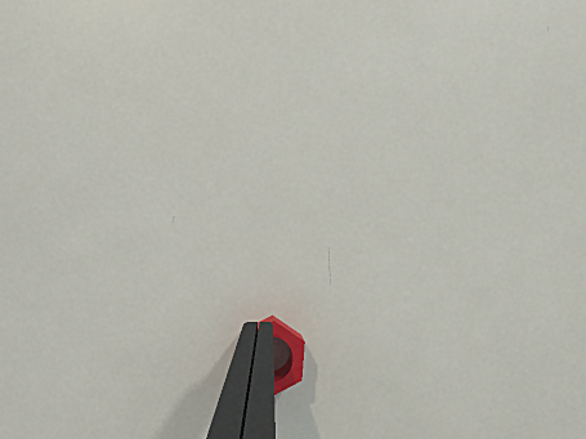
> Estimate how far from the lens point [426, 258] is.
about 130 mm
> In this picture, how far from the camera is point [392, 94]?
about 133 mm
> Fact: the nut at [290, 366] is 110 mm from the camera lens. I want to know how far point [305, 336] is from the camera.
about 119 mm
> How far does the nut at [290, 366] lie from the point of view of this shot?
110 mm
